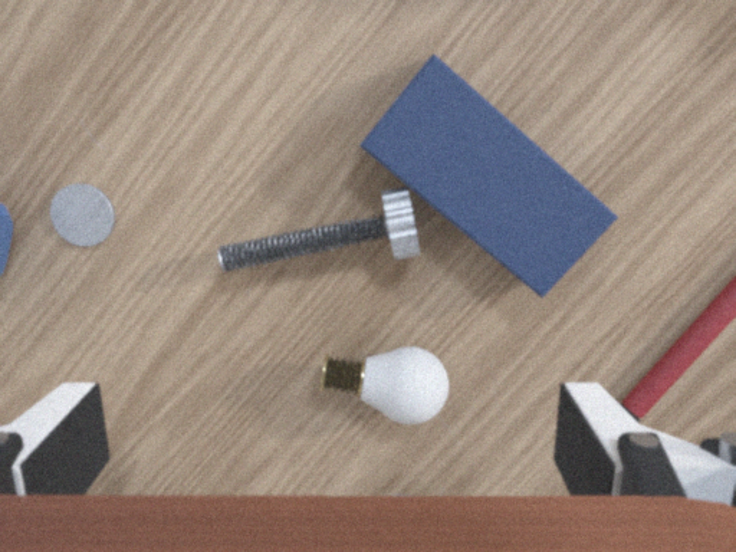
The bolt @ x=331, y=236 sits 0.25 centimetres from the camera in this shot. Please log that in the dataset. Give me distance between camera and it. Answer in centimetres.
About 17.2 centimetres, going by the photo. Is 0.25 centimetres a typo?
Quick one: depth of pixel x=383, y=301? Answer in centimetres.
18.9 centimetres.
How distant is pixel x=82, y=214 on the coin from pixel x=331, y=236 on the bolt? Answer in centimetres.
7.3 centimetres.
